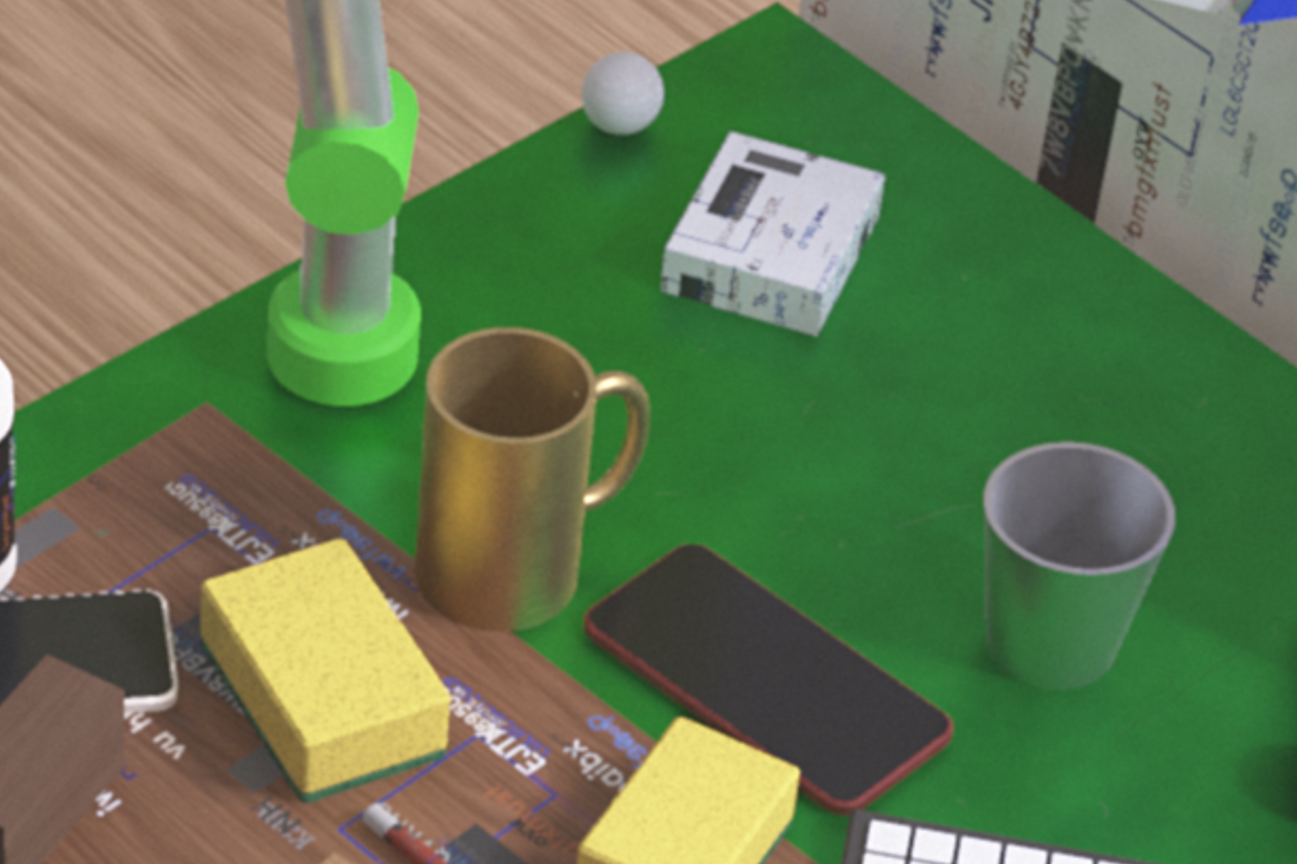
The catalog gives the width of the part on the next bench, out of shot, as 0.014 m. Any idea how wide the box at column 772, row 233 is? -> 0.08 m
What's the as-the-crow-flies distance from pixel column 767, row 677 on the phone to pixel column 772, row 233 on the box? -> 0.27 m
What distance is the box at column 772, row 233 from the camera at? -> 2.23 m
